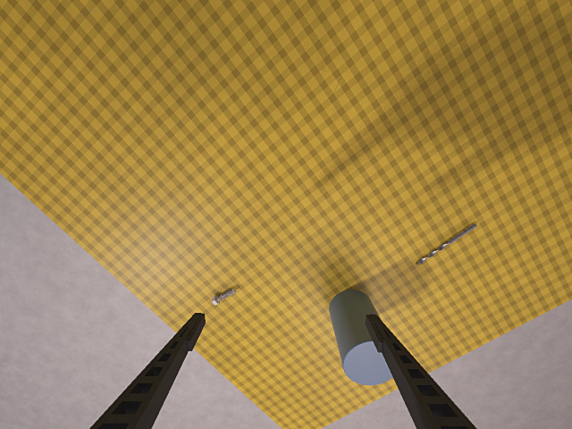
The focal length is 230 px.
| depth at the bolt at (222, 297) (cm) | 26 |
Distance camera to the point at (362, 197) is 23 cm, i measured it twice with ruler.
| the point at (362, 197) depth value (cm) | 23 |
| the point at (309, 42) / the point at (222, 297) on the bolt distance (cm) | 26 |
